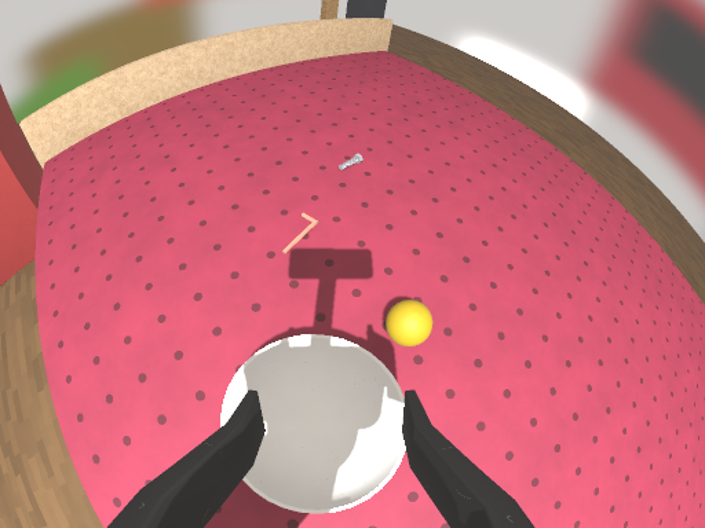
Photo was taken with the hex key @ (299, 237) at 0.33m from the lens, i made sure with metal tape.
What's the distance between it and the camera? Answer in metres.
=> 0.33
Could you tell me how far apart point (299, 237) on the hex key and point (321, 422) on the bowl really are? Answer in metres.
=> 0.193
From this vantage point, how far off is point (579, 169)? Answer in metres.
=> 0.545
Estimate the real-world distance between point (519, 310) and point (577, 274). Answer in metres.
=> 0.144
